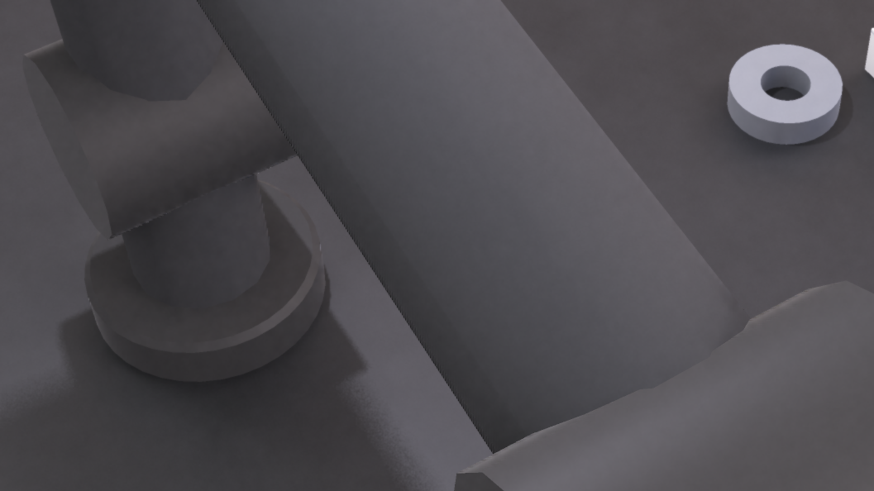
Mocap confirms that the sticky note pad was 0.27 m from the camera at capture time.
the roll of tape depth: 1.156 m
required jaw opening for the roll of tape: 0.071 m
